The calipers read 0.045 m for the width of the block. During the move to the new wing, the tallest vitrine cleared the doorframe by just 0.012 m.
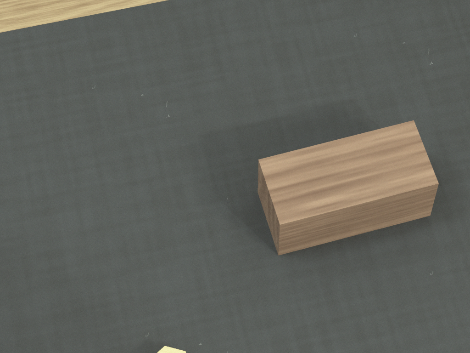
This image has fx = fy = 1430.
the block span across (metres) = 0.045
